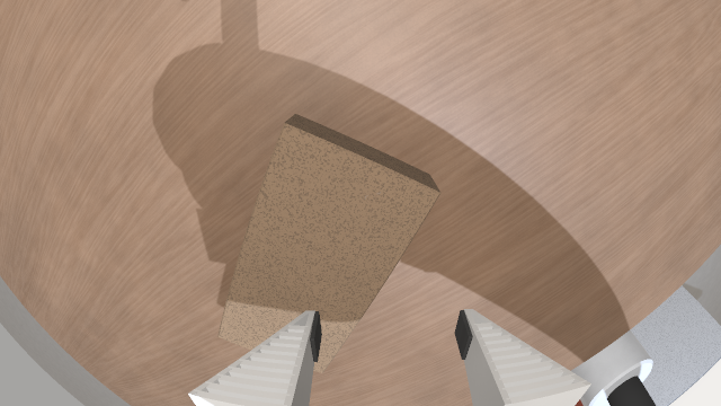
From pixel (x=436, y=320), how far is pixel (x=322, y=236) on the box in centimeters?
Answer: 9.9 centimeters or so.
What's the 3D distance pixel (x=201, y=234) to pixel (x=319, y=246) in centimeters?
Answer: My estimate is 7.2 centimeters.
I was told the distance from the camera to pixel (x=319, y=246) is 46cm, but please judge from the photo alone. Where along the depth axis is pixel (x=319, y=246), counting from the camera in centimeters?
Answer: Pixel (x=319, y=246) sits about 13 centimeters away.
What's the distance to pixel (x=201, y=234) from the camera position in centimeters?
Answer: 15.4 centimeters from the camera.
